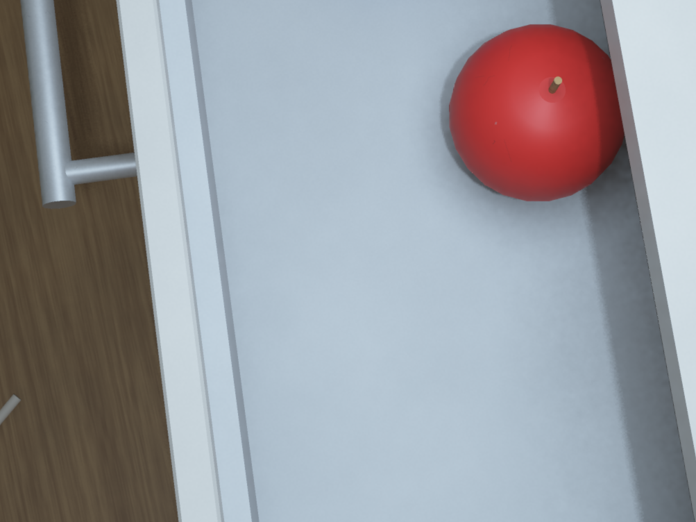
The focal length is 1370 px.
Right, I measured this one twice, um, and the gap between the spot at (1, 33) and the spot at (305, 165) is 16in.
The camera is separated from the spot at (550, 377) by 19in.
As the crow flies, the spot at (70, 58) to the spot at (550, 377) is 18in.
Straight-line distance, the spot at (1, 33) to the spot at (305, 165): 16in.
